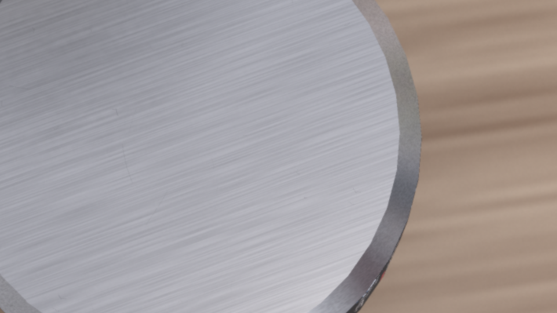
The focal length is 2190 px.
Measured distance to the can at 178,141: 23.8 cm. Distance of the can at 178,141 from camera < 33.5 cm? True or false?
true
